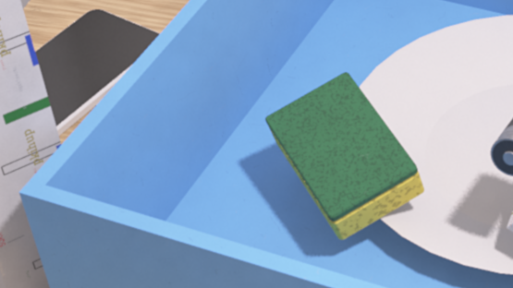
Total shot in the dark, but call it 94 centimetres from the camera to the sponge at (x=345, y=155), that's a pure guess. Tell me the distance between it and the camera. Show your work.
Actual size ~ 6.3 cm
Endpoints: (302, 182), (387, 126)
Size in pixels = sqrt((387 - 302)**2 + (182 - 126)**2) = 102 px
Focal length ~ 1330 px
Depth = focal length * actual size / size in pixels = 1330 * 6.3 / 102 = 82.1 cm
